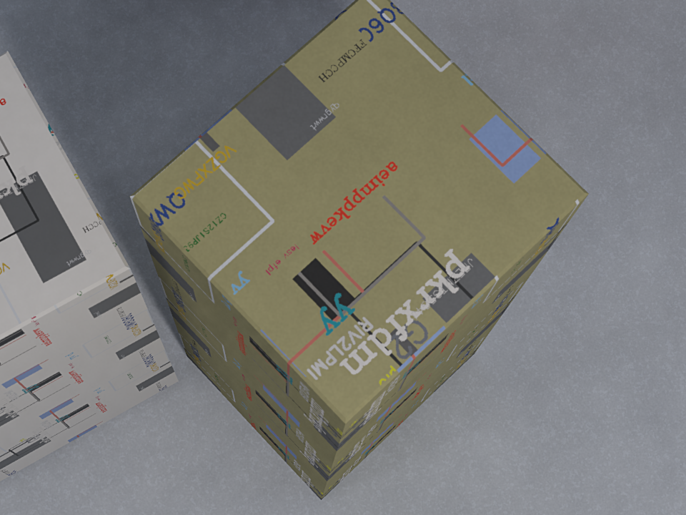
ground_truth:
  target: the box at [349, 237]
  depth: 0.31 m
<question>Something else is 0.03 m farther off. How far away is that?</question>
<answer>That would be 0.34 m.</answer>
